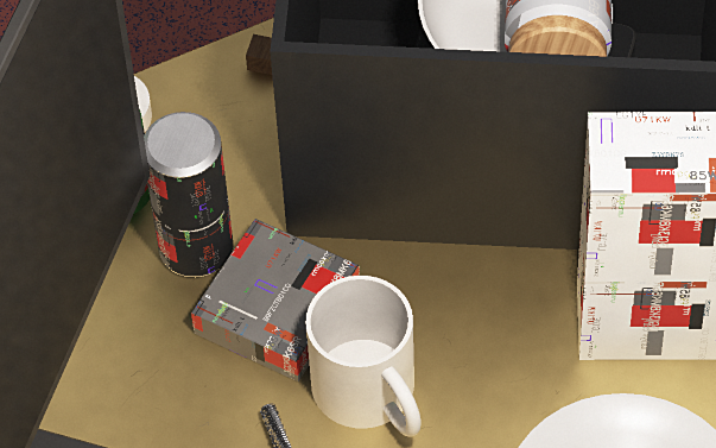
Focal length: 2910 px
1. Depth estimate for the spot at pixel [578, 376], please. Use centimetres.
Approx. 200 cm.
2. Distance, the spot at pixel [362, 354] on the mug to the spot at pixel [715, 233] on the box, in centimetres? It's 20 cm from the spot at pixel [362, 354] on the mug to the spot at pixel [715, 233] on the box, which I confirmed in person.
20 cm.
